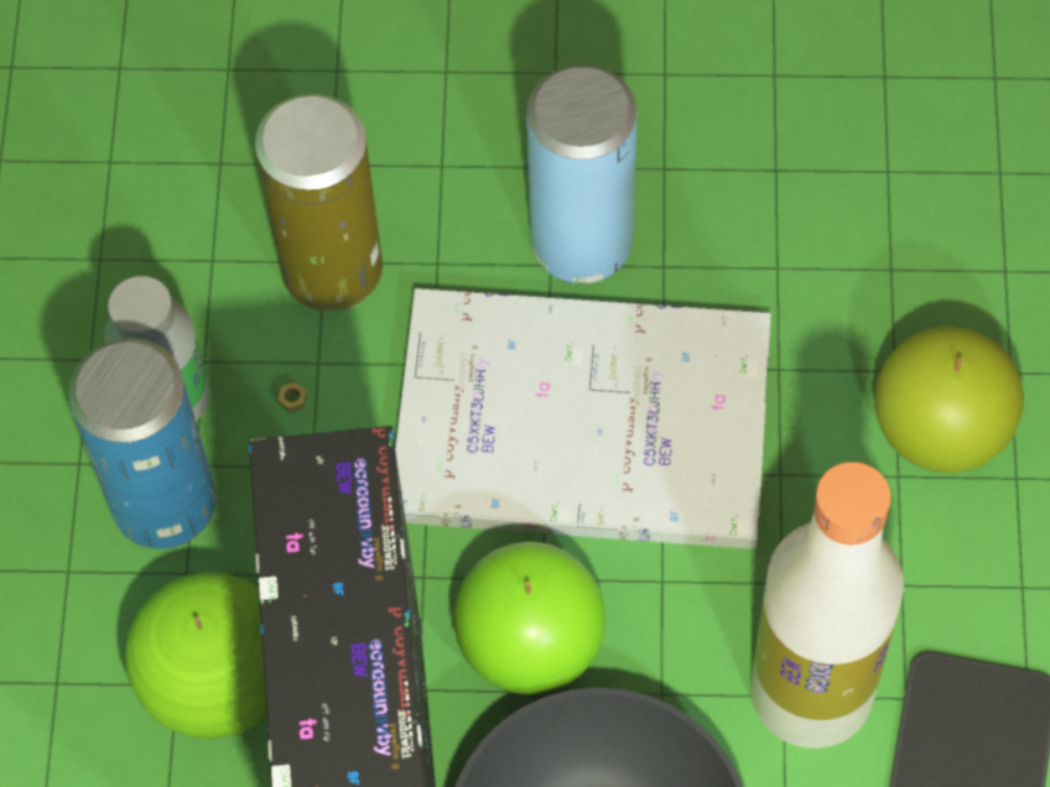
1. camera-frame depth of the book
141 centimeters.
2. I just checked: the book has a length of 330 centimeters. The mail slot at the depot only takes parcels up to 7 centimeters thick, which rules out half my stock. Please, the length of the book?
I think there's been a mix-up: it looks like 18 centimeters, not 330 centimeters.
